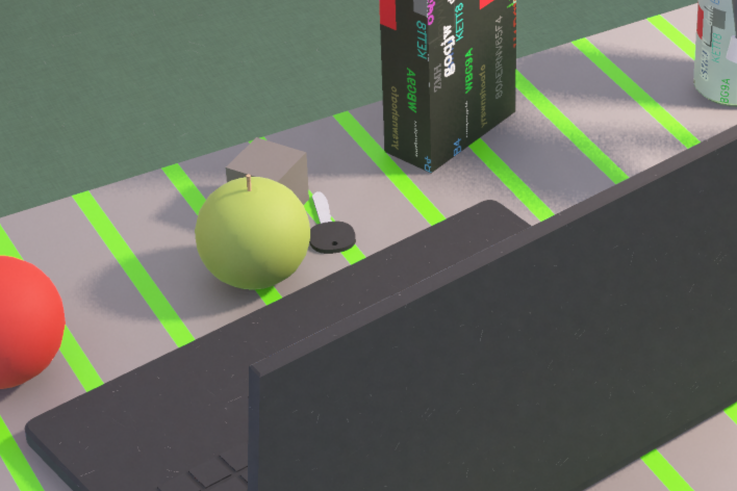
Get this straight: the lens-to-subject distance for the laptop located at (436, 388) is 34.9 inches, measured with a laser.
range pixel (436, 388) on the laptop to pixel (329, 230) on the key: 10.9 inches
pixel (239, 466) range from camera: 39.8 inches
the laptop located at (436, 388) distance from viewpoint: 34.9 inches
